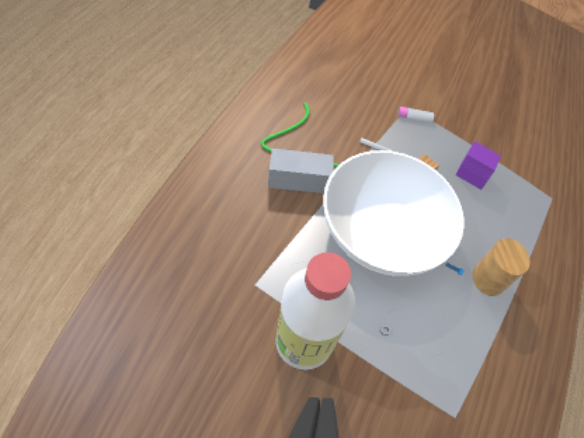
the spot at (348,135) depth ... 58.8cm
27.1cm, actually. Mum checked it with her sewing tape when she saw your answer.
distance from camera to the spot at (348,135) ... 27.1cm
